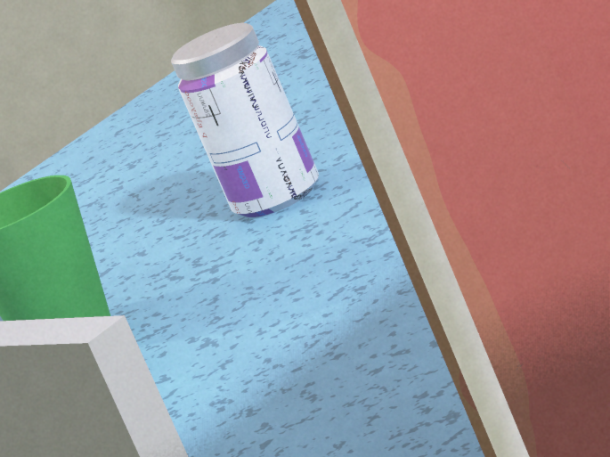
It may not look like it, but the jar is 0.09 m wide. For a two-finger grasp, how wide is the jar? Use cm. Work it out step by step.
Physical size ≈ 9.0 cm (given)
There's nothing to calculate: the width is 9.0 cm.
